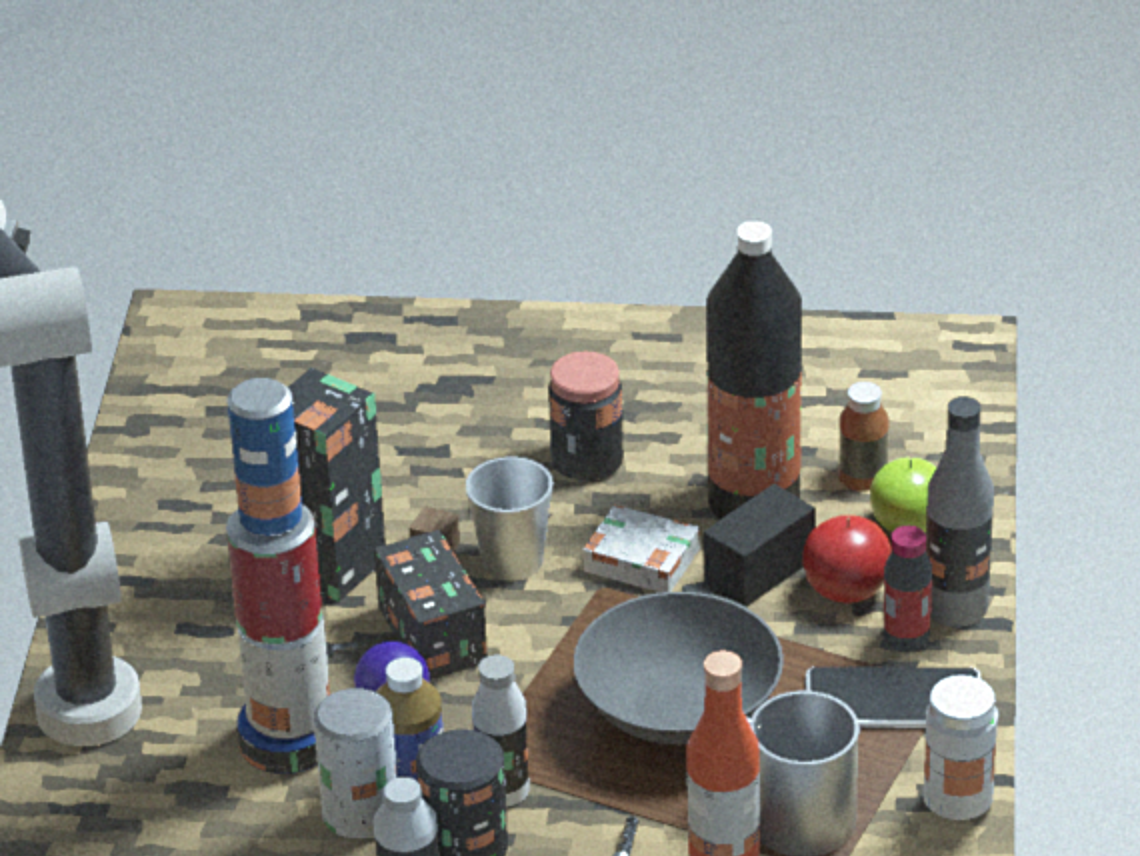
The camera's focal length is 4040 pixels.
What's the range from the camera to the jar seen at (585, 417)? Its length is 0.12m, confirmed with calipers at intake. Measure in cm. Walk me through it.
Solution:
Actual size ≈ 12.0 cm (from the question)
Endpoints: (583, 352), (588, 480)
Size in the image = √((588 - 583)² + (480 - 352)²) = 128 px
Distance = focal length · actual size / size in the image = 4040 · 12.0 / 128 = 378.8 cm
